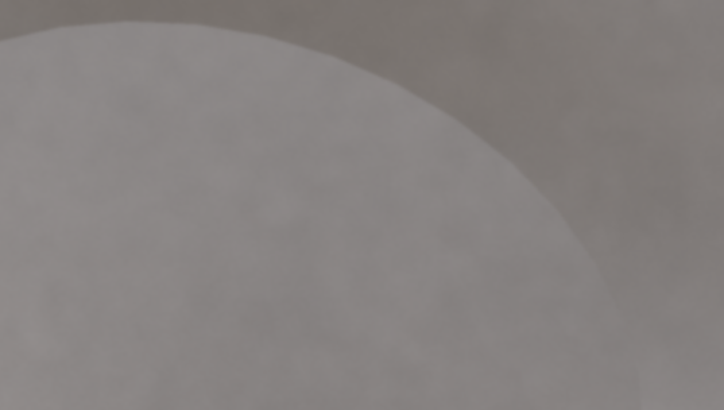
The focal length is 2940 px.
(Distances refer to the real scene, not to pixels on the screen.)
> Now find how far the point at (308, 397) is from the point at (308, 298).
0.8 in
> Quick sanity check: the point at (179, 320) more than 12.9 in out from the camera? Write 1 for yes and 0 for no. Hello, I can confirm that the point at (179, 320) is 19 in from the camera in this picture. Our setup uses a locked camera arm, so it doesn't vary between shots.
1
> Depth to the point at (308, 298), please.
19.4 in
